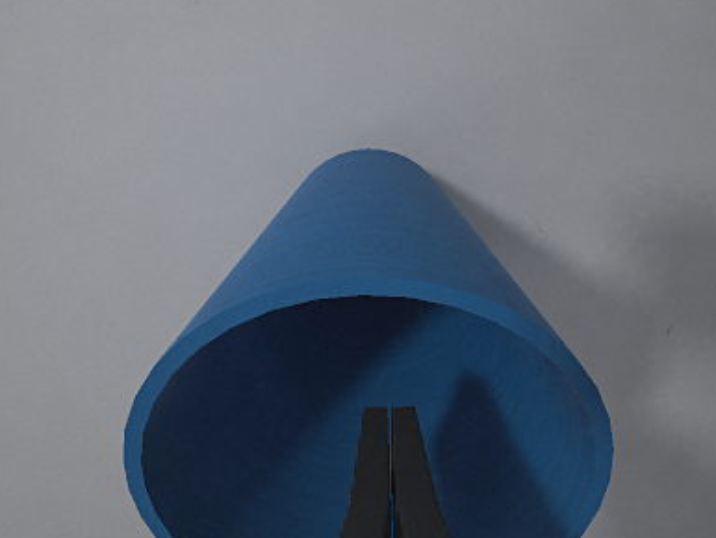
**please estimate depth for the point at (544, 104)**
159 mm

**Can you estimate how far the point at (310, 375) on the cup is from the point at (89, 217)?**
105 mm

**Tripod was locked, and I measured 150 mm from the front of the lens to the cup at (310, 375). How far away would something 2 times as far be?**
300 mm

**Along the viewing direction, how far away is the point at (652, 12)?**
140 mm

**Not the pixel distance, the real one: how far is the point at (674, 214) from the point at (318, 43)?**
142 mm

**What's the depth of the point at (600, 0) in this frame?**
139 mm

